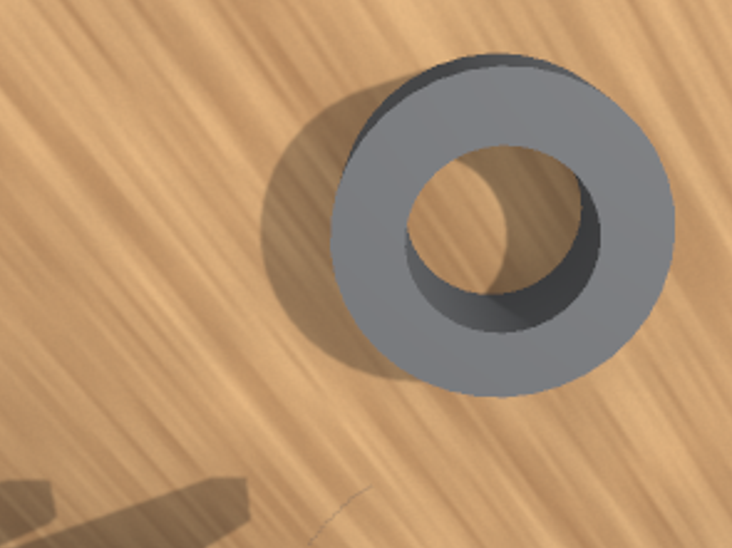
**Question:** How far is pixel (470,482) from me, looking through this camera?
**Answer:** 188 mm

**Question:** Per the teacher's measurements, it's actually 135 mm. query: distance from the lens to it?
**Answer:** 135 mm

